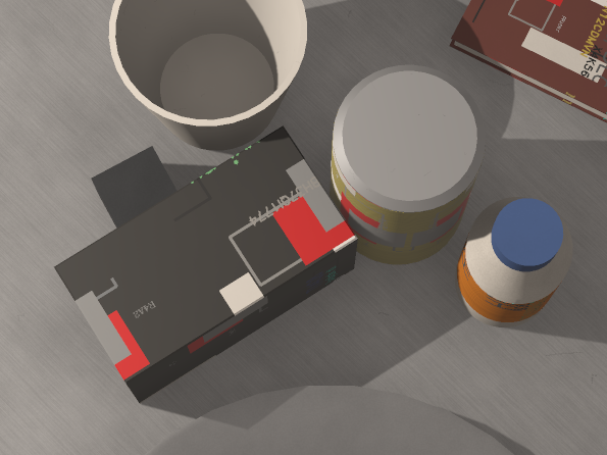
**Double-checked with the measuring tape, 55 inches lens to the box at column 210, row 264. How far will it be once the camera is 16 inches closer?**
39 inches

